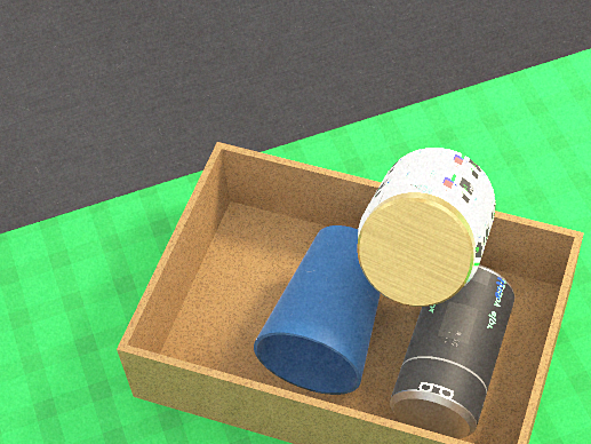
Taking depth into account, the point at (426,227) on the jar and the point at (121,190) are 144.9 centimeters apart.
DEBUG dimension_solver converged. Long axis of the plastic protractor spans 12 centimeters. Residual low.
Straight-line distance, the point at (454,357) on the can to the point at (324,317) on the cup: 9.9 centimeters.
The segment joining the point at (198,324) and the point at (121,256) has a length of 9.6 centimeters.
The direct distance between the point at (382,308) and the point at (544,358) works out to 16.1 centimeters.
